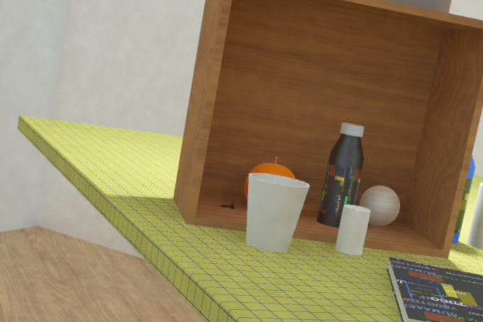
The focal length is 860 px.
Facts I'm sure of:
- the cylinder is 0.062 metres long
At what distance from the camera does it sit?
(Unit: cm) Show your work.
Actual span = 6.2 cm, as given
Edges: (347, 254), (357, 205)
Span in the image = sqrt((357 - 347)^2 + (254 - 205)^2) = 50 px
Distance from the camera = focal length * actual span / span in the image = 860 * 6.2 / 50 = 106.6 cm
